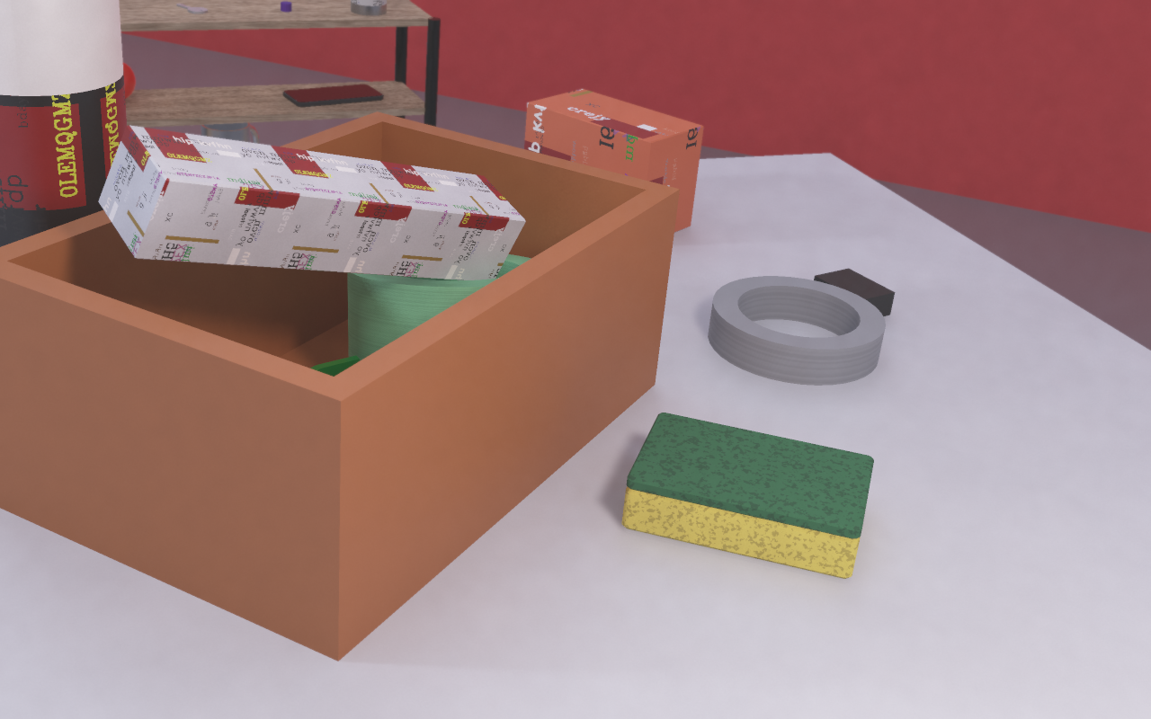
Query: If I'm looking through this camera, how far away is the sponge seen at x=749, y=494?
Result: 638mm
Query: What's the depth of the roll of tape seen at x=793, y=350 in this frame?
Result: 801mm
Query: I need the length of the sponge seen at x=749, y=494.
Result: 110mm
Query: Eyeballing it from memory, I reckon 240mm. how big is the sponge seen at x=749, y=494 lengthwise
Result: 110mm
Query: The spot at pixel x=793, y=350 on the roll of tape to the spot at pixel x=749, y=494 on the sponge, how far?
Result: 182mm
